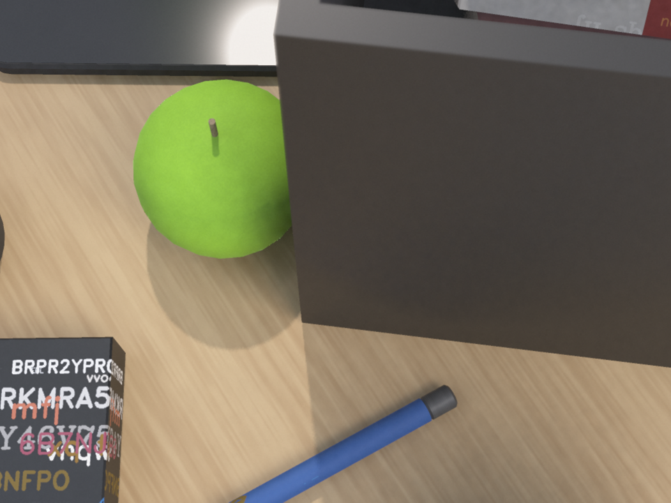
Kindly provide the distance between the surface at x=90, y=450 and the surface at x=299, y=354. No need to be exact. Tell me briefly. The straight-line distance between the surface at x=90, y=450 and the surface at x=299, y=354 is 9 centimeters.
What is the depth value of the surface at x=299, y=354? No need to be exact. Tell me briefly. Measured from the camera, the surface at x=299, y=354 is 41 centimeters away.
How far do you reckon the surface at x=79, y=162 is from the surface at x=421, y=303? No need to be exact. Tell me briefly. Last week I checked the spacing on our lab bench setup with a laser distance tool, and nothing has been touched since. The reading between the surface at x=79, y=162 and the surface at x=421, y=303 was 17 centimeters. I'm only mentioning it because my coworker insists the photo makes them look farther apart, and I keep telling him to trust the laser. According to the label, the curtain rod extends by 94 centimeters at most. Measured in 3D, the distance from the surface at x=79, y=162 to the surface at x=421, y=303 is 17 centimeters.
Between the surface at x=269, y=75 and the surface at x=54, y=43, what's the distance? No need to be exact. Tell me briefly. The distance from the surface at x=269, y=75 to the surface at x=54, y=43 is 10 centimeters.
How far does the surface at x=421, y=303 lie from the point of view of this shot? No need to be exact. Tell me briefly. The surface at x=421, y=303 is at a depth of 38 centimeters.
